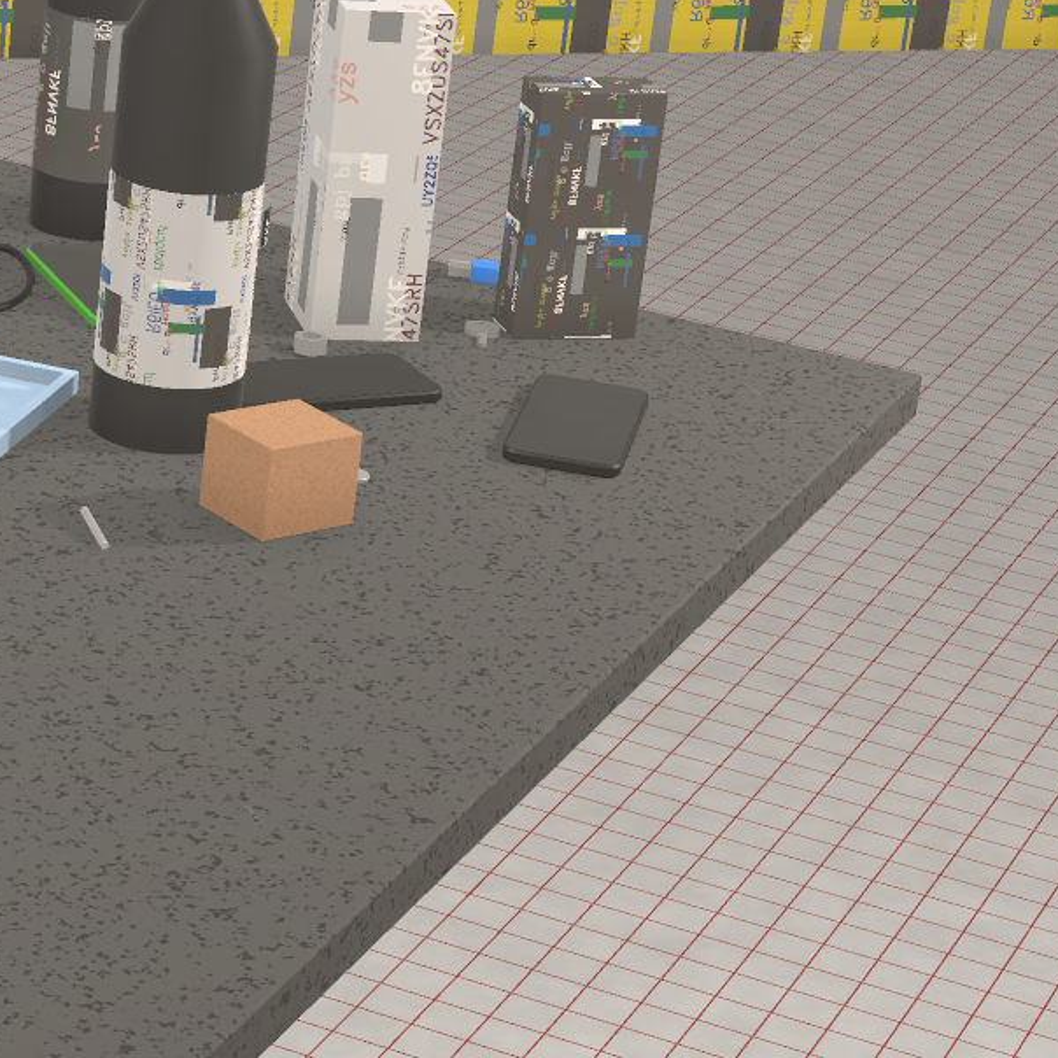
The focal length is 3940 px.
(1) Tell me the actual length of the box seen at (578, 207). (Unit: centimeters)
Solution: 17cm.
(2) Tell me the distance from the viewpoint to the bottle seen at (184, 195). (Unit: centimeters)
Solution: 219cm.
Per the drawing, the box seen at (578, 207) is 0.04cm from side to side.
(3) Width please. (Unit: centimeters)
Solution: Roughly 9cm. The 0.04cm figure must have the wrong number or unit.
